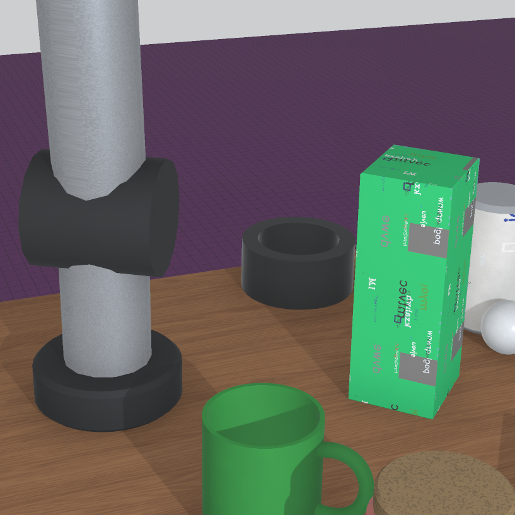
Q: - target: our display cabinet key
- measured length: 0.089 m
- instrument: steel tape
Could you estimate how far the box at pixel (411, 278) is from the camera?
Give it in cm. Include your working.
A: Actual span ≈ 20.3 cm
Edge pixels: (396, 410), (421, 149)
Apparent span = √((421 - 396)² + (410 - 149)²) = 262 px
Focal length ≈ 1170 px
Depth = focal length × actual span / apparent span = 1170 × 20.3 / 262 = 90.7 cm
